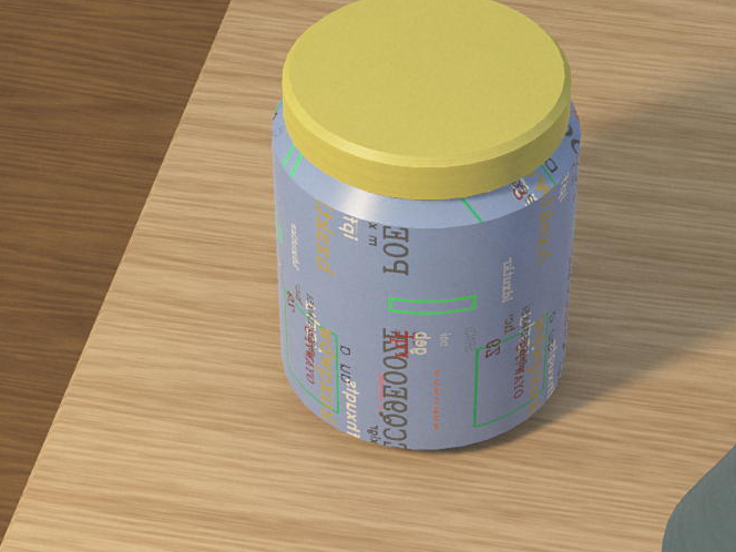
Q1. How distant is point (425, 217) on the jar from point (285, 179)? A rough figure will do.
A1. 4 cm.

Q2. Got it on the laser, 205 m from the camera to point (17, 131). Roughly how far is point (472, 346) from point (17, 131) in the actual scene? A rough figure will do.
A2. 143 cm.

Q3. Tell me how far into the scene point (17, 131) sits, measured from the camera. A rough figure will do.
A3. It looks closer to 205 cm, so I'd double-check that 205 m.

